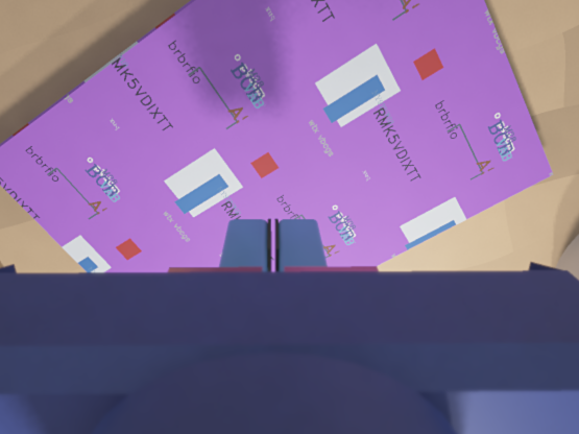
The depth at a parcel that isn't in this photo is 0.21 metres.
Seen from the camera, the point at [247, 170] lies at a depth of 0.19 metres.
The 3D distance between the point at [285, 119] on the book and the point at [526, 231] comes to 0.14 metres.
